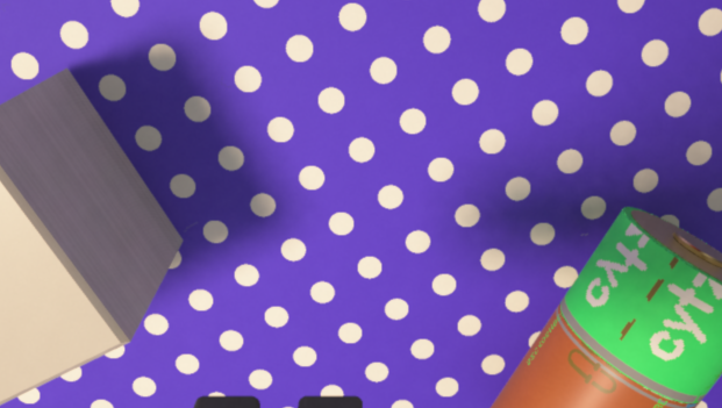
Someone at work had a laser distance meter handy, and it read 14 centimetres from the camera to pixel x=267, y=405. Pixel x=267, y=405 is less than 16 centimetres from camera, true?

yes

